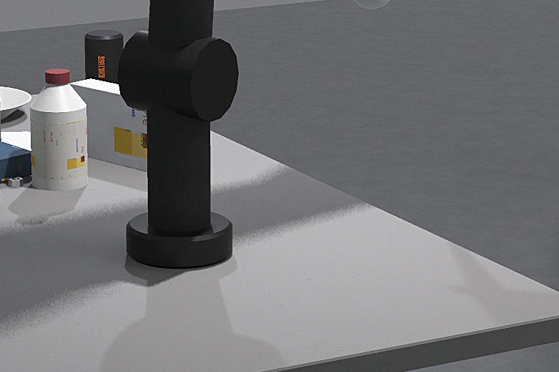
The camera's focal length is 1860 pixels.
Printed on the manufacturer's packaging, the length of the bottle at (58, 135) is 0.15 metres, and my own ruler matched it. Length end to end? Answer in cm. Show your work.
Physical span = 15.0 cm, as given
There's nothing to calculate: the length is 15.0 cm.
